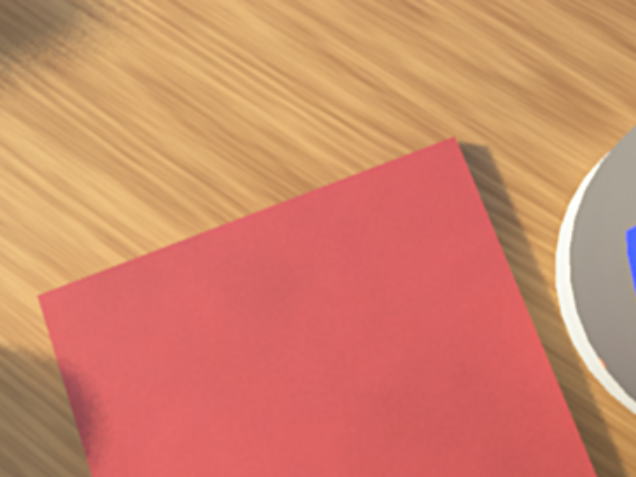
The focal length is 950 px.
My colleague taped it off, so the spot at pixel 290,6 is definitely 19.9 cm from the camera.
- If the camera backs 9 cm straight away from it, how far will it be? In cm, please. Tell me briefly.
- That comes to 28.9 cm.
